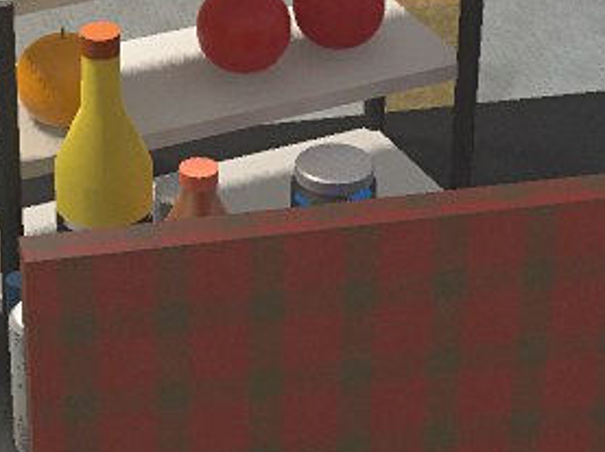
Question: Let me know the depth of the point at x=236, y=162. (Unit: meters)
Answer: 2.13 meters.

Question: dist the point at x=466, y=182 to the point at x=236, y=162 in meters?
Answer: They're about 0.22 meters apart.

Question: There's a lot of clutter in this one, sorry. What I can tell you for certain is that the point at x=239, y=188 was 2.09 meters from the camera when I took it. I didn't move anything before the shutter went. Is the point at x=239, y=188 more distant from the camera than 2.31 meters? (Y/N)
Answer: N

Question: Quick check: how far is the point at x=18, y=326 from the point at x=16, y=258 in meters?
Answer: 0.16 meters

